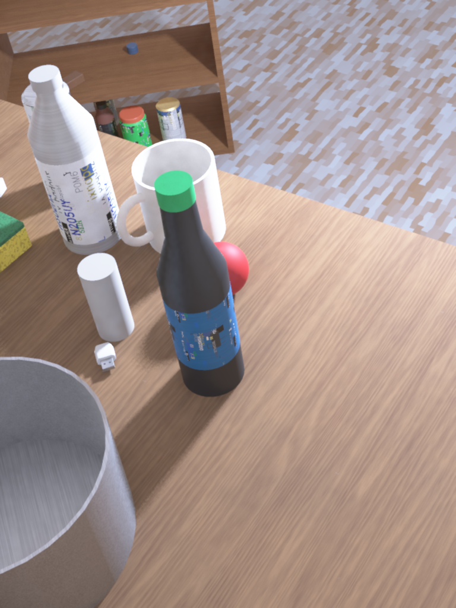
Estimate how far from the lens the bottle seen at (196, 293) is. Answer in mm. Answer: About 720 mm
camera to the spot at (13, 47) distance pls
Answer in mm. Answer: About 3005 mm
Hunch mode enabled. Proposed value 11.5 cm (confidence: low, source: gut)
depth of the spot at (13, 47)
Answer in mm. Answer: About 3005 mm
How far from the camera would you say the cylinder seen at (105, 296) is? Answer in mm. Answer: About 837 mm
